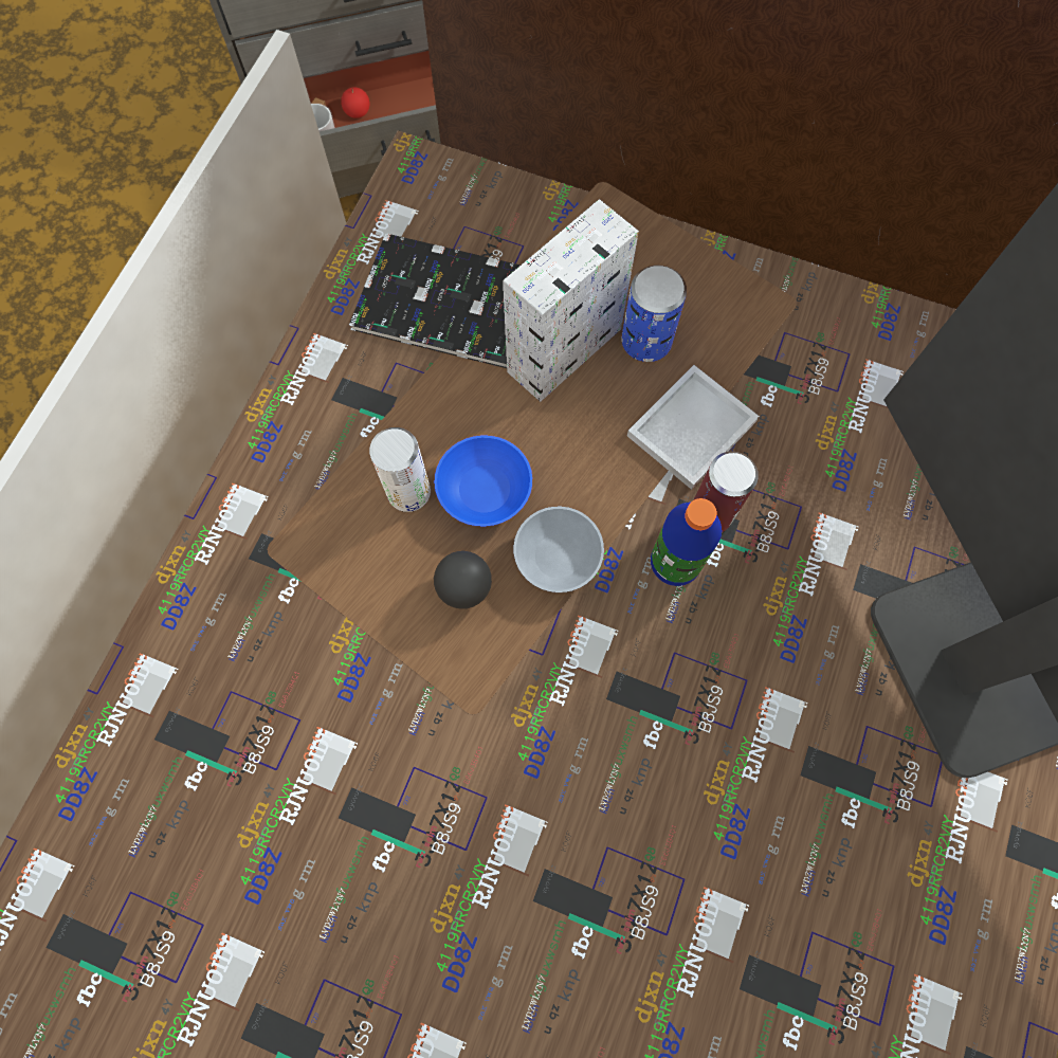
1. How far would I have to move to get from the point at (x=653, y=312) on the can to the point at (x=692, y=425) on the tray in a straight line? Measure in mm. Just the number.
158
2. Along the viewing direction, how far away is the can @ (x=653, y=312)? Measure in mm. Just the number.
1043
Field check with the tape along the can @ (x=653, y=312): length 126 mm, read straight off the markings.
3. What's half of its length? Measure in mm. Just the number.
63
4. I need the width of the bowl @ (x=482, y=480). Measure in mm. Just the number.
116
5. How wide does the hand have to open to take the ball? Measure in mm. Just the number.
64
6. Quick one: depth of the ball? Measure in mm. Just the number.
990
